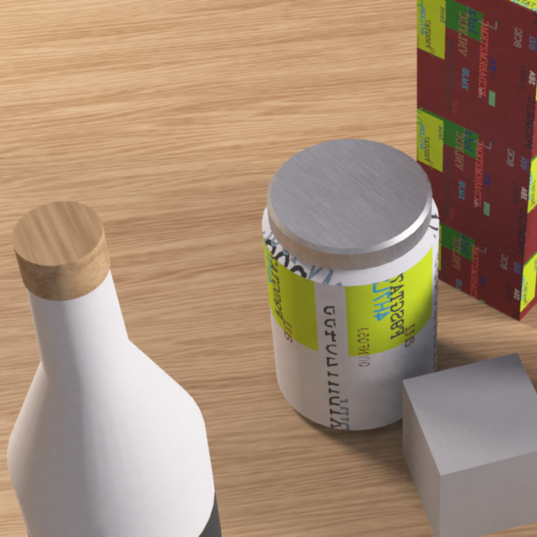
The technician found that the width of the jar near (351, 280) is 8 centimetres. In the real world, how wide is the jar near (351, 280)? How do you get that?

True span ≈ 8.0 cm (as stated)
Answer: 8.0 cm
